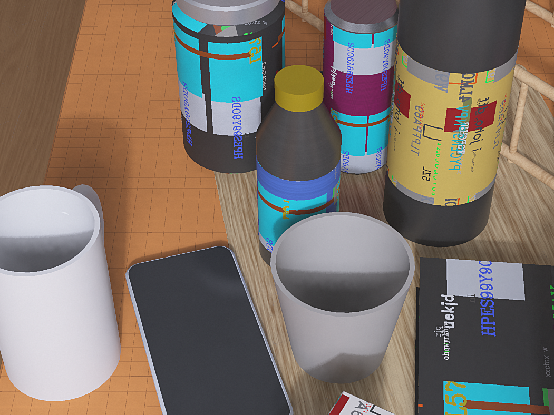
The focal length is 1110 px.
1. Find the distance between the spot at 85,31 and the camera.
0.966 m
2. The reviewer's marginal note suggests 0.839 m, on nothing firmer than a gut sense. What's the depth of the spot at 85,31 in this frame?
0.966 m
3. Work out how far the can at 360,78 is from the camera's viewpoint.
0.761 m
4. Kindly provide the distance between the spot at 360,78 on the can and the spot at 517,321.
0.198 m
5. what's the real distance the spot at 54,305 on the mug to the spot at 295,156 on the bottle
0.172 m
